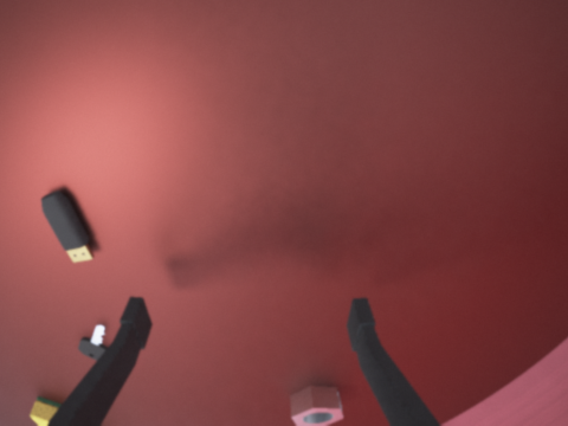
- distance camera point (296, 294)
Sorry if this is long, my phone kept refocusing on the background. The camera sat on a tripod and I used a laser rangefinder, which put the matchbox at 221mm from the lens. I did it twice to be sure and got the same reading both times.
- 173mm
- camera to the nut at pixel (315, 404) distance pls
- 214mm
